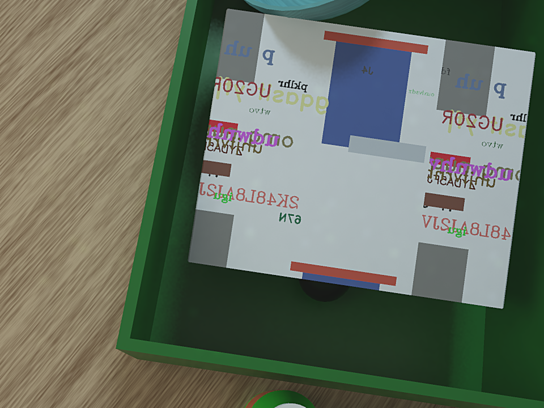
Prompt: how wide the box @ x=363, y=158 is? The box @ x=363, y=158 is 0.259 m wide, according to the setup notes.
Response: 0.259 m

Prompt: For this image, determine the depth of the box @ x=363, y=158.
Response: That's 0.554 m.

